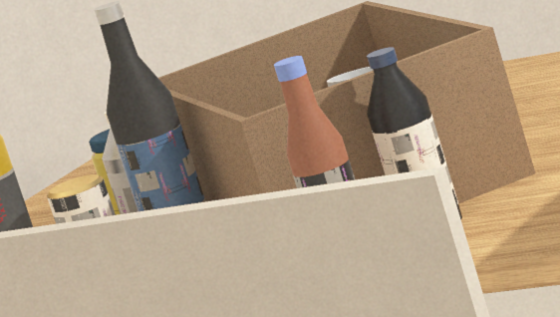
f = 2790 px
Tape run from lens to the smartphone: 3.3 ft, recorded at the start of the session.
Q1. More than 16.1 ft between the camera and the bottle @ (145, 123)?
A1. no

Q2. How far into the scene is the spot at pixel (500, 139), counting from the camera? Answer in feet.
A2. 9.9 ft

